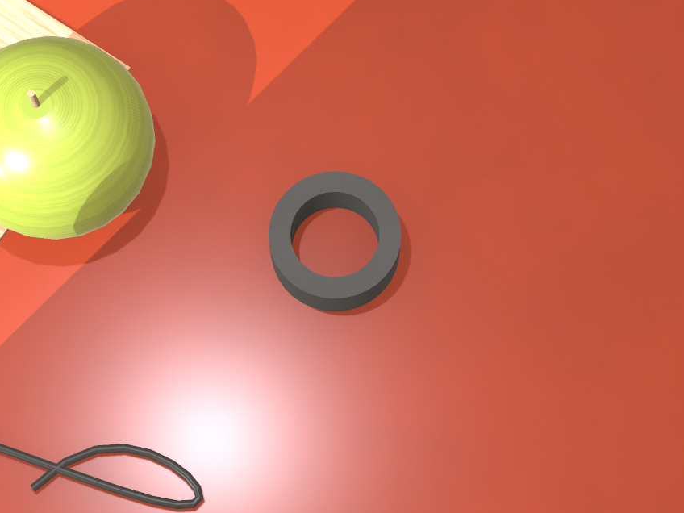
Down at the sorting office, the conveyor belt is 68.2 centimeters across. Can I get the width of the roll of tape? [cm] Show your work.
Depth ~ 60.6 cm
Opposite edges: (269, 241), (400, 241)
Size in pixels = 400 - 269 = 131 px
Focal length ~ 1690 px
Real size = depth * size in pixels / focal length = 60.6 * 131 / 1690 = 4.7 cm
